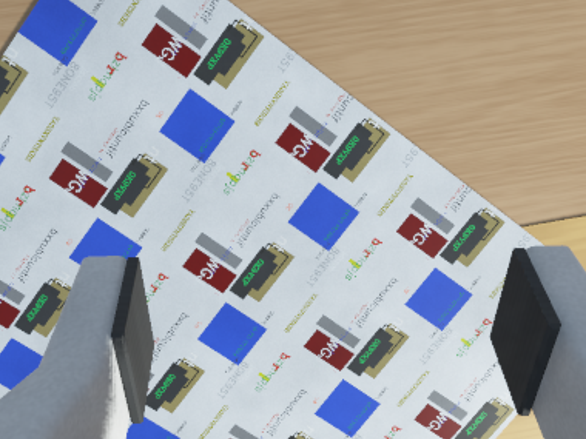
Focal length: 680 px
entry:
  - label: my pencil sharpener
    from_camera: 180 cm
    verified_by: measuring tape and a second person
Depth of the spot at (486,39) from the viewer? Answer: 30 cm
